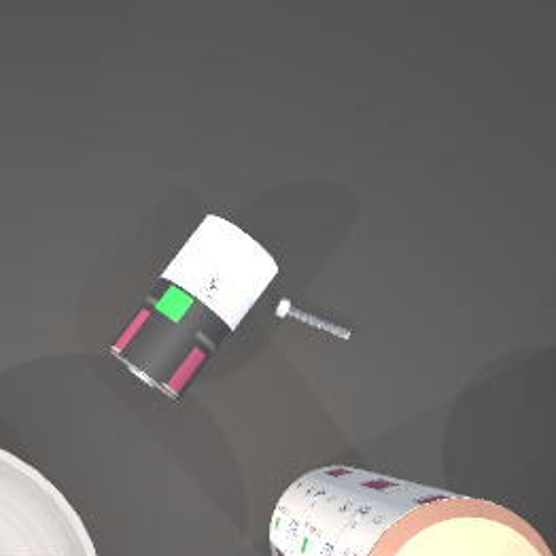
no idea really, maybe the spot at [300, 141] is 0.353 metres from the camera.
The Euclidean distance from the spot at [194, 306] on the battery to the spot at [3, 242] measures 0.081 metres.
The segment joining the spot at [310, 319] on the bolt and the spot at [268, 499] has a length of 0.072 metres.
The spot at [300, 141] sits 0.339 metres from the camera.
